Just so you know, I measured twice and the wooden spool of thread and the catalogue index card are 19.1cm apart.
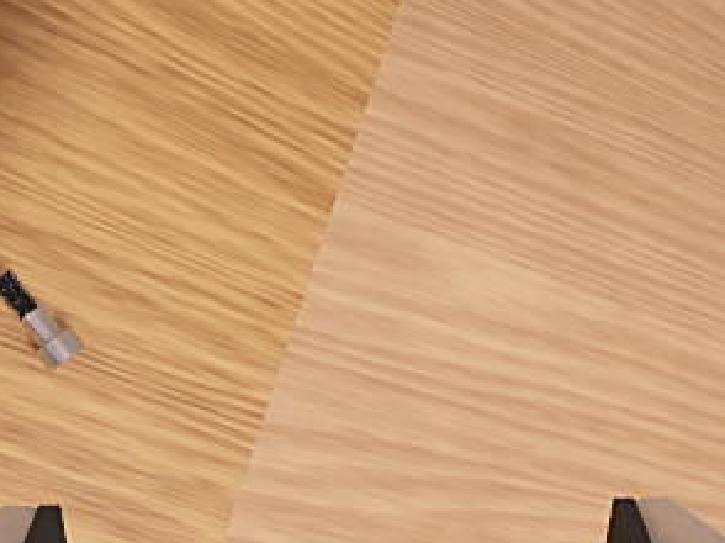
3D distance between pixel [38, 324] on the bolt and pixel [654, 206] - 26.4cm
